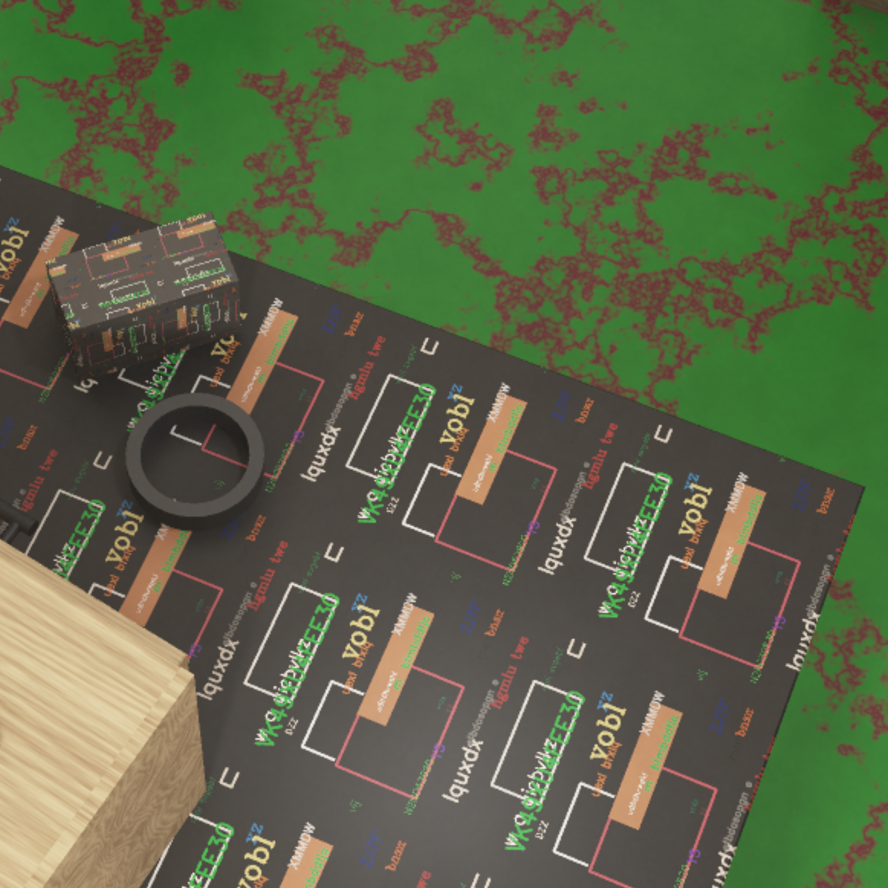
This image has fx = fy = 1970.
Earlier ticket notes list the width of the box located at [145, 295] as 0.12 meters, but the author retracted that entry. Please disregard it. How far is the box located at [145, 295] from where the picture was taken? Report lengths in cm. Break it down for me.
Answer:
Actual span ≈ 9.0 cm
Edges: (128, 235), (165, 355)
Span in the image = √((165 − 128)² + (355 − 235)²) = 126 px
Depth = focal length × actual span / span in the image = 1970 × 9.0 / 126 = 140.7 cm
